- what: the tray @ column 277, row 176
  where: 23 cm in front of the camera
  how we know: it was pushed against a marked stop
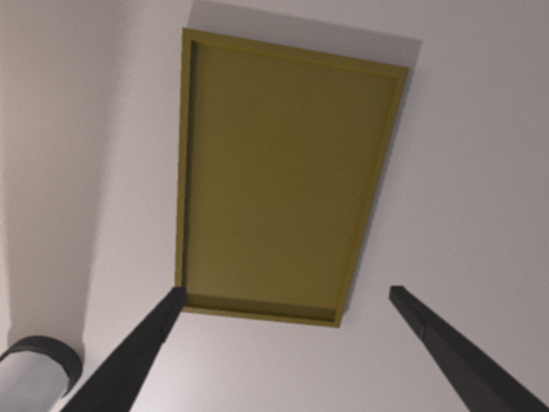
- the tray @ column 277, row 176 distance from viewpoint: 23 cm
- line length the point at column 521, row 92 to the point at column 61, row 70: 35.2 cm
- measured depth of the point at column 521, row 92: 22 cm
